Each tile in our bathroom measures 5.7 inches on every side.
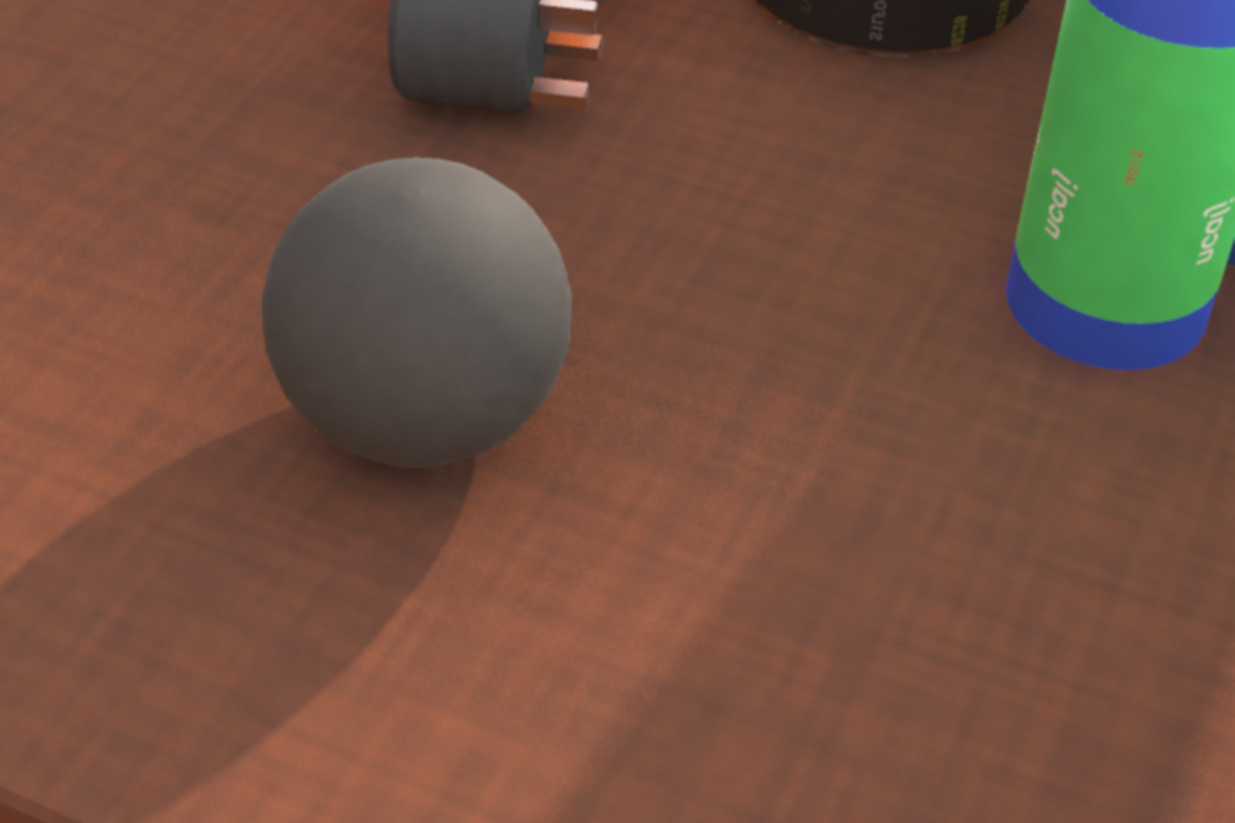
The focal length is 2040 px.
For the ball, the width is 2.5 inches.
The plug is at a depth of 20.5 inches.
